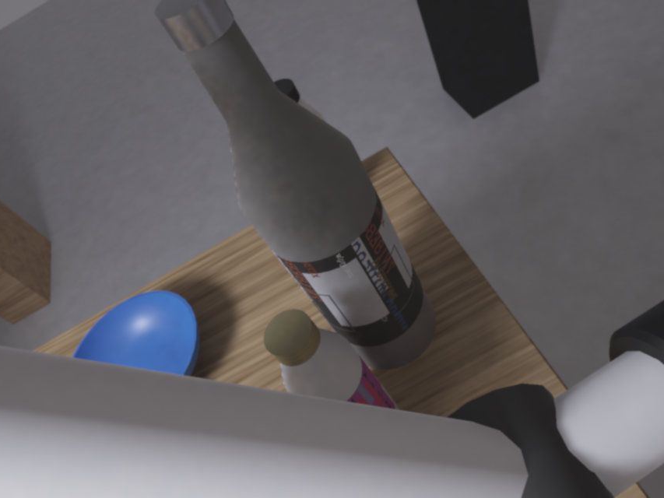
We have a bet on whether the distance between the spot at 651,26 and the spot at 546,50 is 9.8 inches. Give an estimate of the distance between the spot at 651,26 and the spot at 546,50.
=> 11.7 inches or so.
